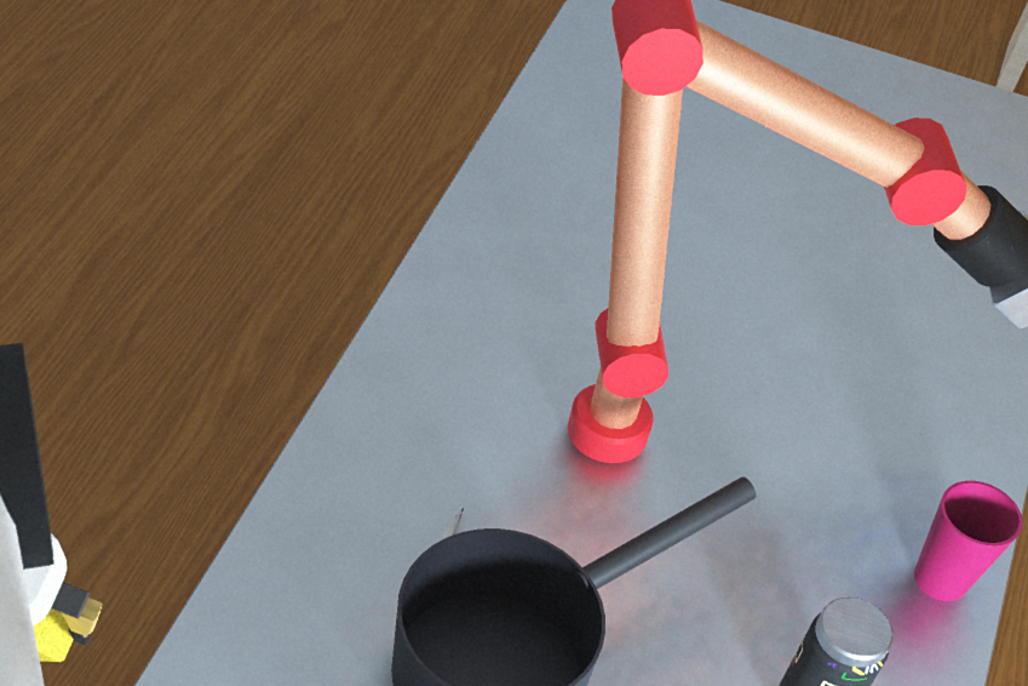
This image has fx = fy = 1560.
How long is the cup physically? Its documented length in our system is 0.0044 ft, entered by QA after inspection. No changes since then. About 0.4 ft, going by the photo. Is 0.0044 ft a typo?
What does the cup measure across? 0.2 ft
